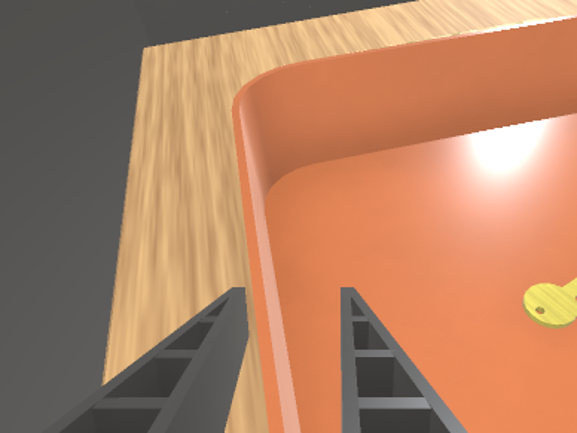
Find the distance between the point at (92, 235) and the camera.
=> 65.5 inches
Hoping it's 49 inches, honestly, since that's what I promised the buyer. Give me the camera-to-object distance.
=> 65.5 inches
